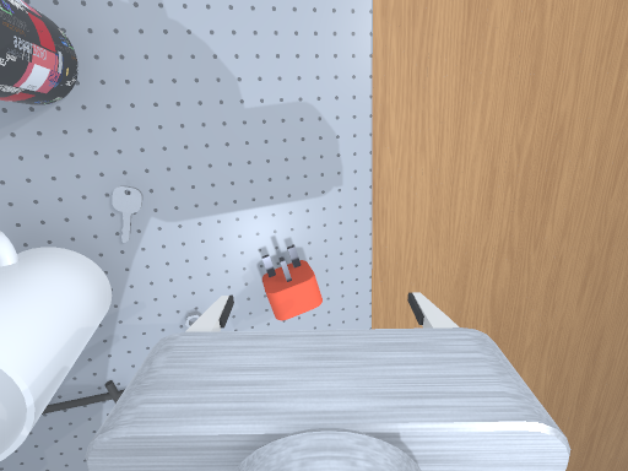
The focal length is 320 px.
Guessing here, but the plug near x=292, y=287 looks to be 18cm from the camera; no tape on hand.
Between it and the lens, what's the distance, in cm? 24cm
